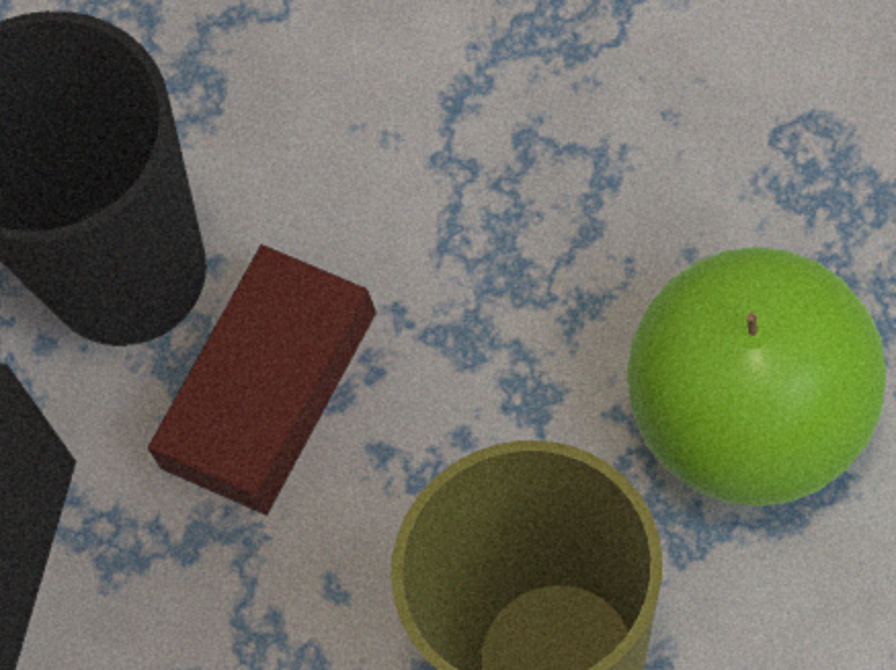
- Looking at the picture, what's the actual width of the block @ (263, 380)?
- My estimate is 0.038 m.
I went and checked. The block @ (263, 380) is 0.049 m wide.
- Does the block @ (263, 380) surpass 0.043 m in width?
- Yes
